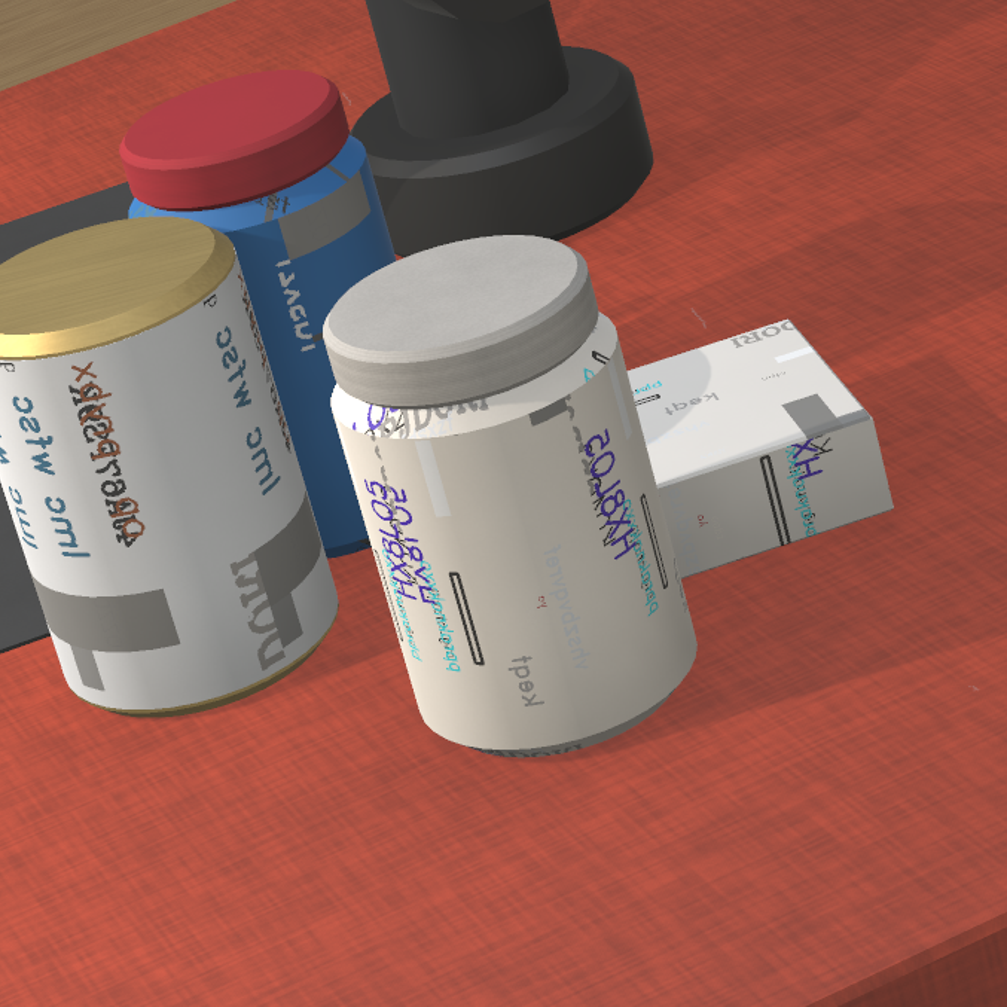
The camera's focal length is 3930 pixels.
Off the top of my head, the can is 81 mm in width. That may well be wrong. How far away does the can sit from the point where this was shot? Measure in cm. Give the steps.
Actual size ~ 7.3 cm
Opposite edges: (10, 513), (286, 423)
Size in pixels = sqrt((286 - 10)**2 + (513 - 423)**2) = 290 px
Distance = focal length * actual size / size in pixels = 3930 * 7.3 / 290 = 98.9 cm
